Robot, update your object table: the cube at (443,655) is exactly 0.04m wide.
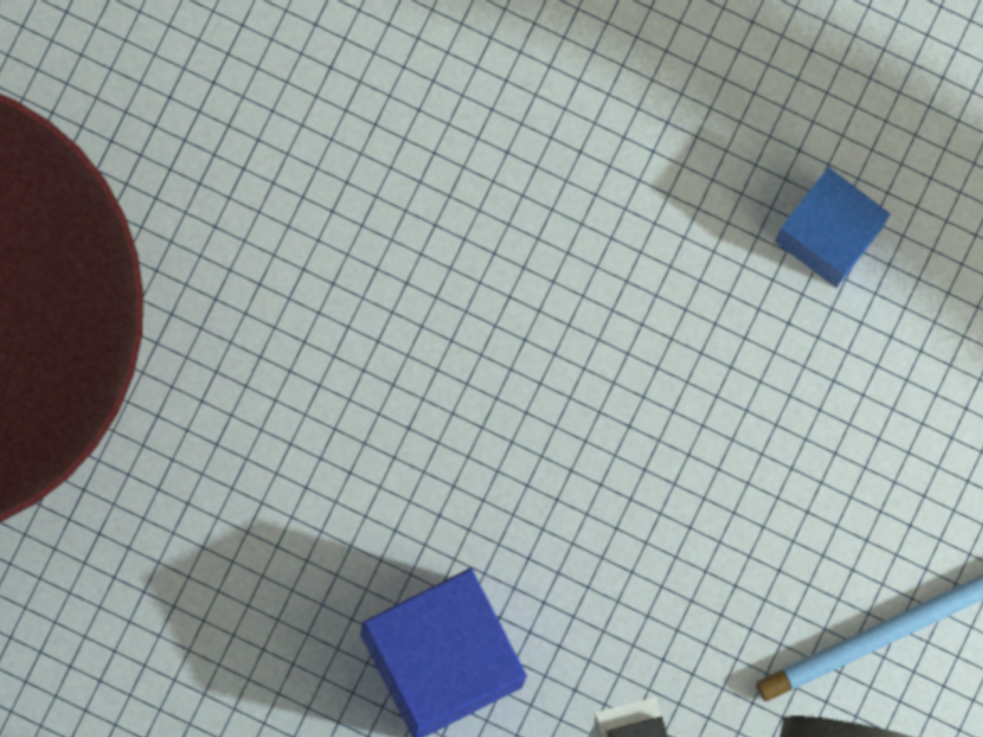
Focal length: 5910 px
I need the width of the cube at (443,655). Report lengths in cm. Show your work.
Actual size = 4.0 cm (your figure)
There's nothing to calculate: the width is 4.0 cm.
